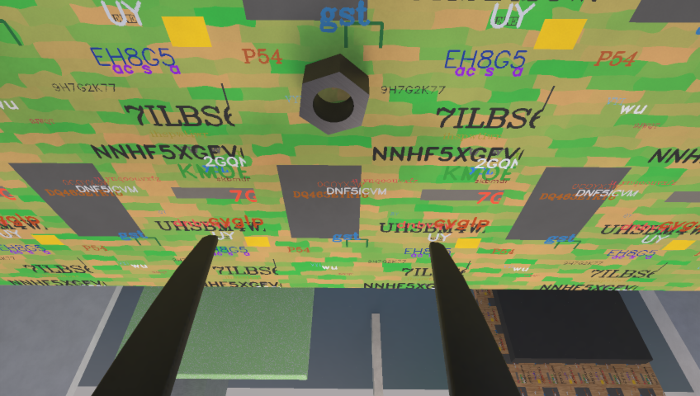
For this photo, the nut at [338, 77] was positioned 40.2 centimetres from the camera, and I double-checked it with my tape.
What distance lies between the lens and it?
40.2 centimetres
